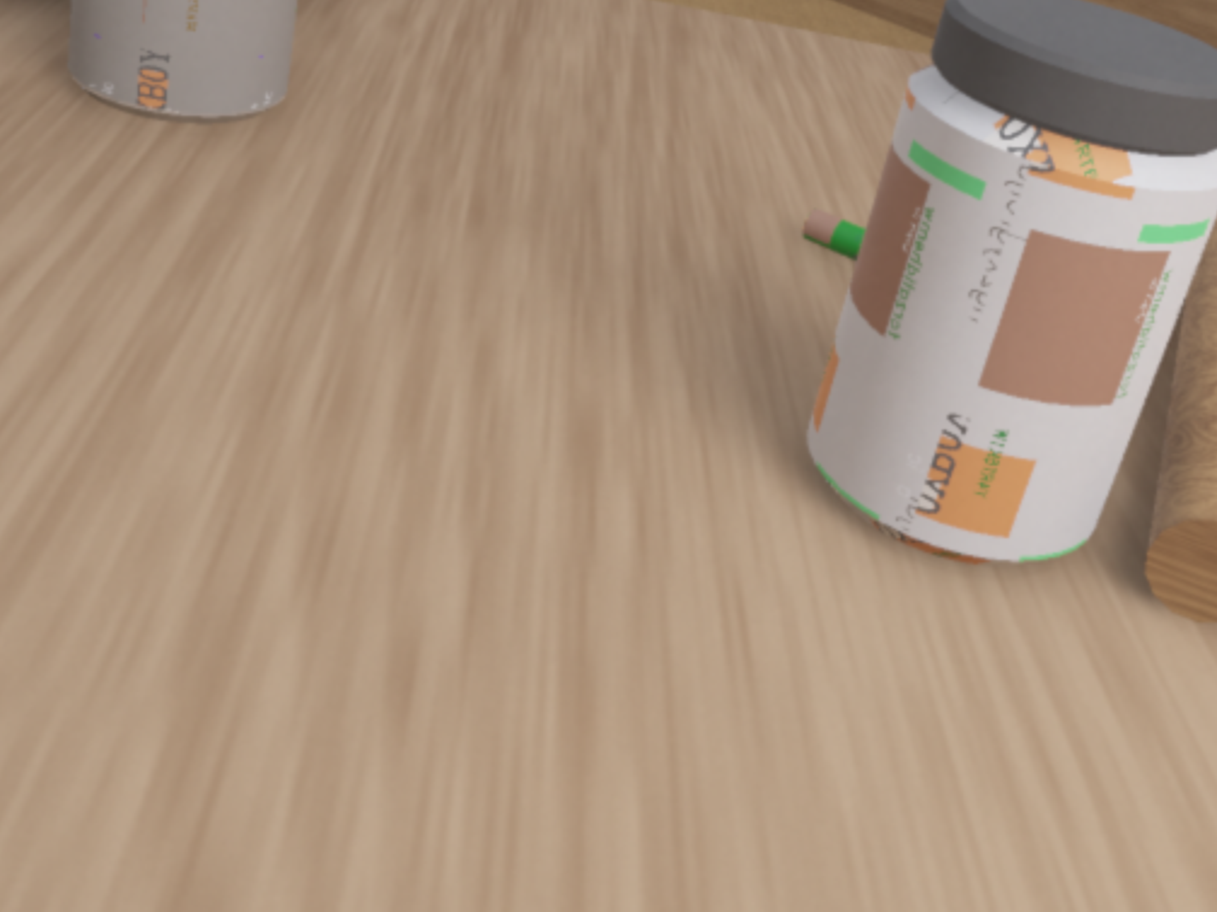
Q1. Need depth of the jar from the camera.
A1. 29.3 cm

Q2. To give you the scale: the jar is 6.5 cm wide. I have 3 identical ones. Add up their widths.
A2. 19.5 cm

